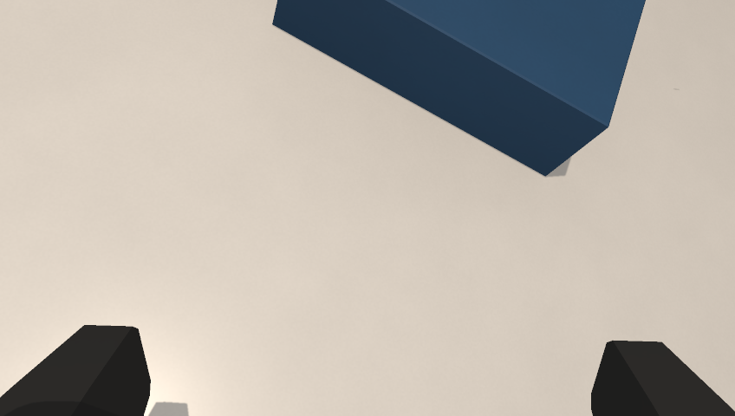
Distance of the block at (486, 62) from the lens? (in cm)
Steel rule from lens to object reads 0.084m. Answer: 8.4 cm
